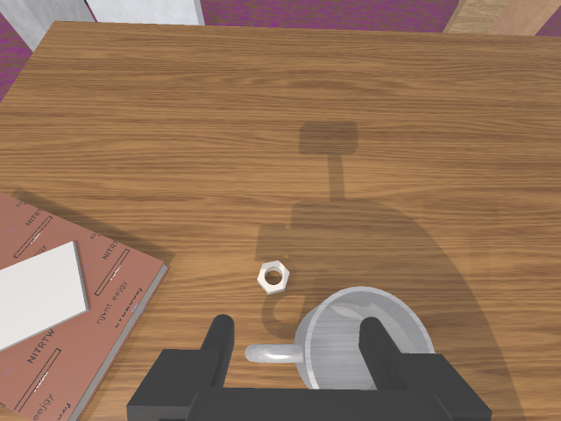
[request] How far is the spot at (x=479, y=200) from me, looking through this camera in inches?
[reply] 11.5
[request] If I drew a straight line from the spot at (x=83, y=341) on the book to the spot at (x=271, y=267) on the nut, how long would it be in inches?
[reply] 6.2
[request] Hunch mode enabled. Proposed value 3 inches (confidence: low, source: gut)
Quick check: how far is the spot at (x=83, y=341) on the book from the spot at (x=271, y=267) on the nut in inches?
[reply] 6.2
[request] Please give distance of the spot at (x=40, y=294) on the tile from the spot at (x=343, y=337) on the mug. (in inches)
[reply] 9.9
